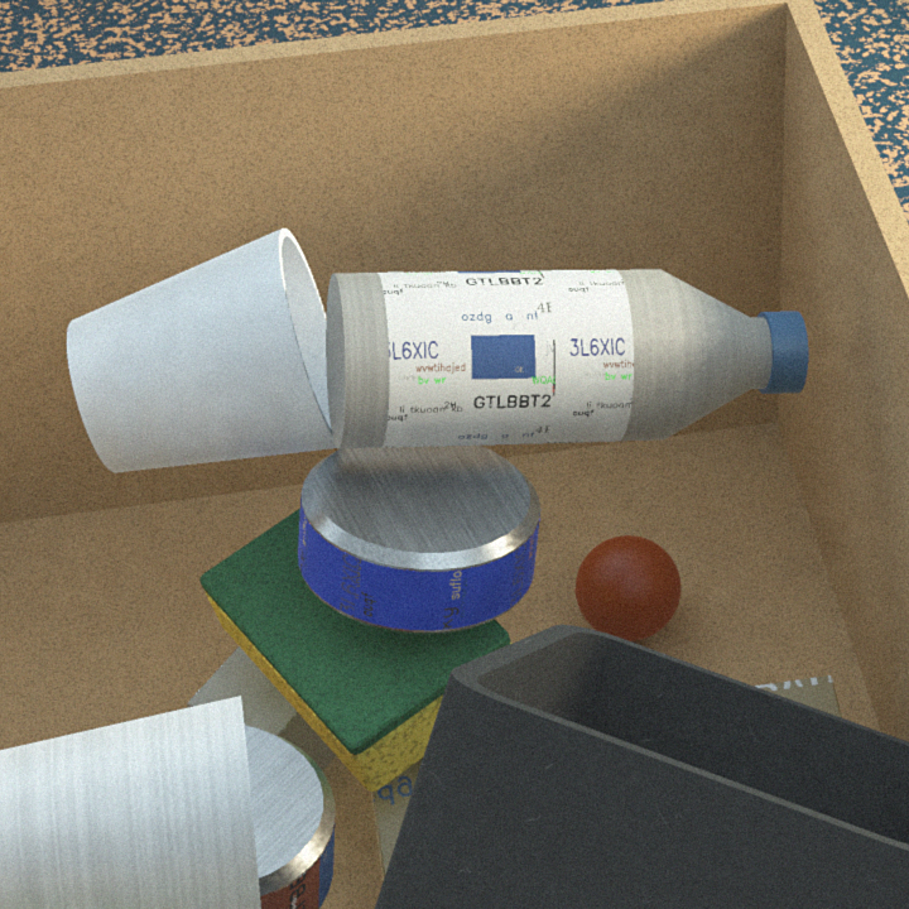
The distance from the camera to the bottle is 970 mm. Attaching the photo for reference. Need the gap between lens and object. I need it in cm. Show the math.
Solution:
Distance from the camera ≈ 97.0 cm (from the question)
So the depth is 97.0 cm.
